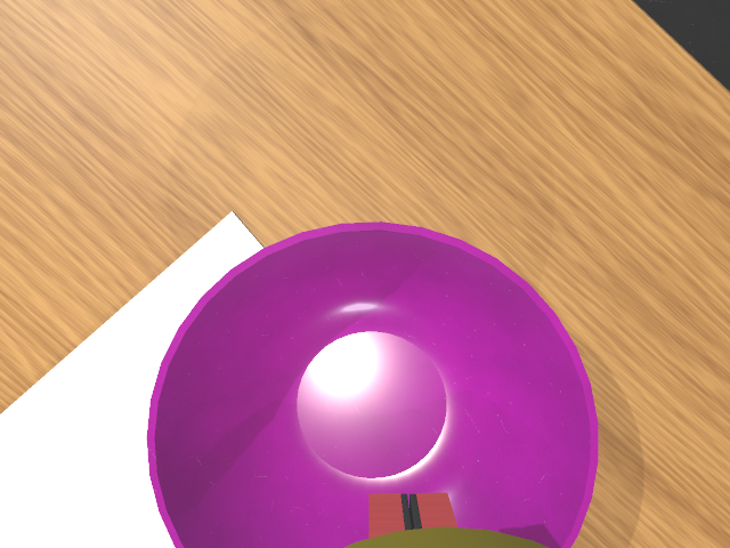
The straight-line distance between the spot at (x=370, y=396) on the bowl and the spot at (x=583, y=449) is 4 inches.
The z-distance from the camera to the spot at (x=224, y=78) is 9 inches.
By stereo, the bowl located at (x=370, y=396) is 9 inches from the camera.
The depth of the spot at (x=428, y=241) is 7 inches.
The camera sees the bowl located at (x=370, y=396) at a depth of 9 inches.
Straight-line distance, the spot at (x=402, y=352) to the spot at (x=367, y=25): 6 inches.
